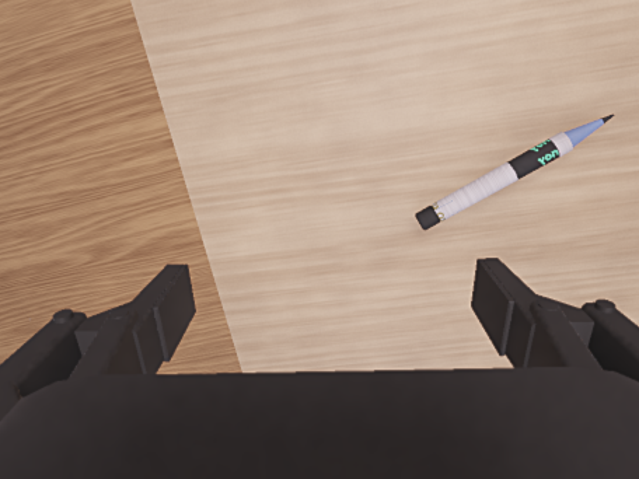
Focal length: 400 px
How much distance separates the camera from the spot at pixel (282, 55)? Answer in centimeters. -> 21.3 cm
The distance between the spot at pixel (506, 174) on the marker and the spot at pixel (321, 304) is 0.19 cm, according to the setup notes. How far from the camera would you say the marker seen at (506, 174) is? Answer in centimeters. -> 22 cm
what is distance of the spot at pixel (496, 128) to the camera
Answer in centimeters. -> 22.1 cm
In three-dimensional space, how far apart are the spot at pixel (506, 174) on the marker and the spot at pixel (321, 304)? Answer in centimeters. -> I think there's been a mix-up: it looks like 14.2 cm, not 0.19 cm.
